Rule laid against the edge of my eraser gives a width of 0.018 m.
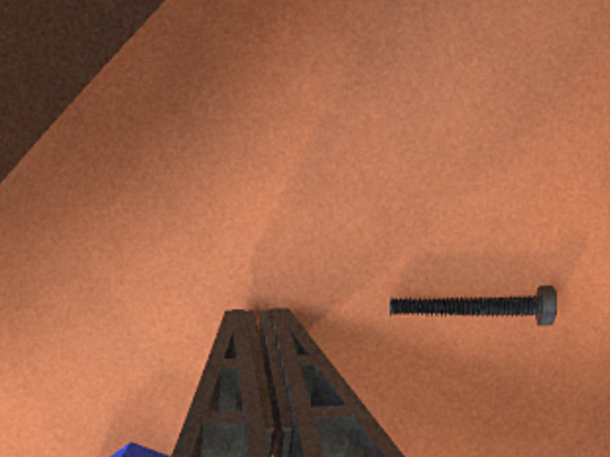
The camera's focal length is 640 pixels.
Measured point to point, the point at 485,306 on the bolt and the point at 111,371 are 0.085 m apart.
